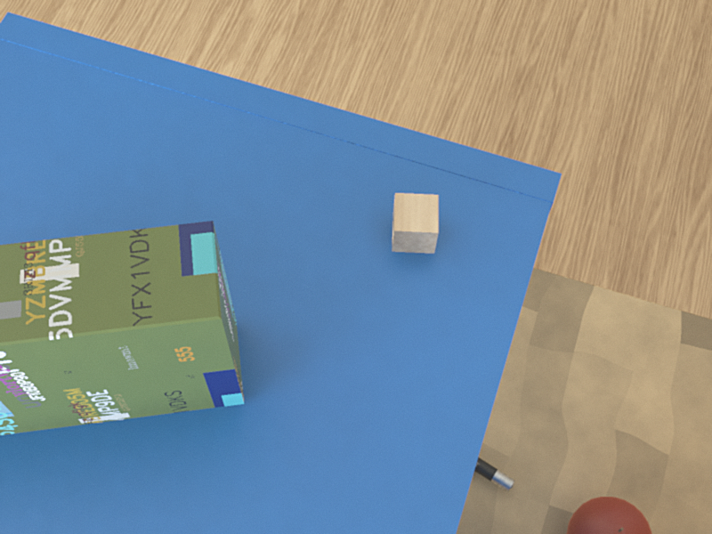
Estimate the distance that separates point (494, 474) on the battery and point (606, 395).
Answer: 158mm
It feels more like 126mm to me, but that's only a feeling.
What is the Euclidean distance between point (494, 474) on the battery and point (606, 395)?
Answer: 158mm
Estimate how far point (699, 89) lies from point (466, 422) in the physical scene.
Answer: 1787mm
